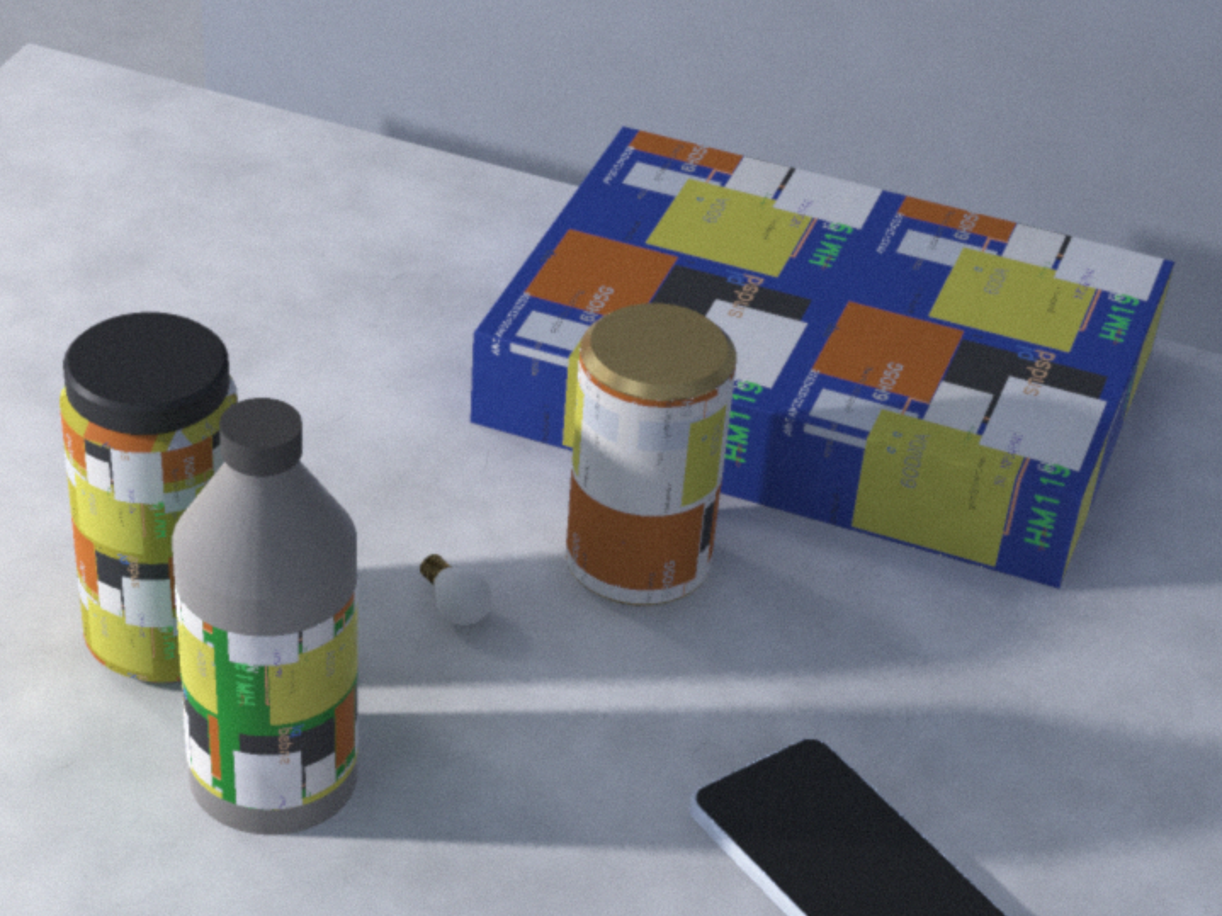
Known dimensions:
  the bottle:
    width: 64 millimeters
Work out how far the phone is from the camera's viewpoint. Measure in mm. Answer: 955 millimeters
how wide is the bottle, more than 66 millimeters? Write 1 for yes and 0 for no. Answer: 0
